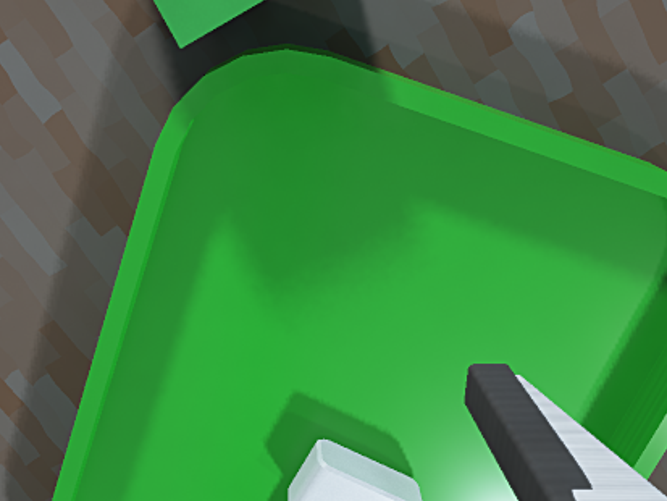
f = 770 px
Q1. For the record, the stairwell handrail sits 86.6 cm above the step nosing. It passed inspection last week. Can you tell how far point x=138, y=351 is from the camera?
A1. 27.9 cm

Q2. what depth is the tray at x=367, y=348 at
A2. 28.3 cm

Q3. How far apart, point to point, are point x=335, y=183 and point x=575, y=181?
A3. 7.9 cm

